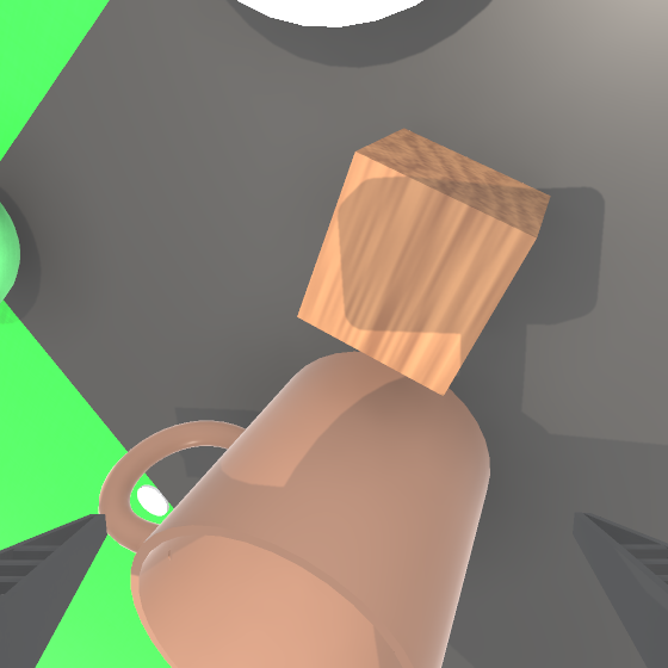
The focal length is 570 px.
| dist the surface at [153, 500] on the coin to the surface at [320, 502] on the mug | 19cm |
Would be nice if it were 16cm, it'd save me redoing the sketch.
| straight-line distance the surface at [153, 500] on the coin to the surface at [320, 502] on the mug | 19cm |
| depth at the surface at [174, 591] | 18cm |
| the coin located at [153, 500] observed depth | 31cm |
